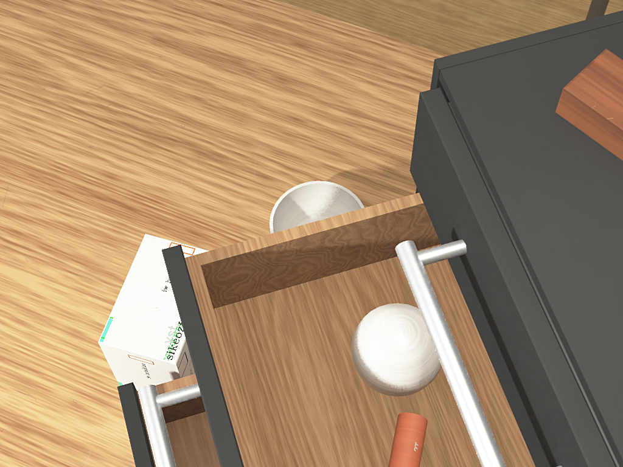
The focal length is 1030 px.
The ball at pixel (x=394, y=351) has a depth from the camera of 602 mm.
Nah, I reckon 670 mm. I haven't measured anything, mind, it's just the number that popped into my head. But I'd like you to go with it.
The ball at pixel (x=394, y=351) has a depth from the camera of 602 mm.
